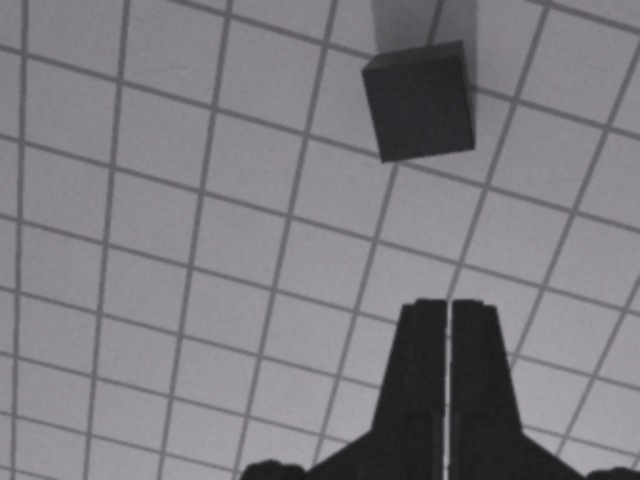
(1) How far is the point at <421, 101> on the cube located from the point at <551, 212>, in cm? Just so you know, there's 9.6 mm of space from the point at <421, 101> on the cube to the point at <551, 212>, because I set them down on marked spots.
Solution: About 9.6 centimeters, going by the photo. Is 9.6 mm a typo?
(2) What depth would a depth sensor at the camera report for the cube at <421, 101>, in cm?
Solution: 22.5 centimeters
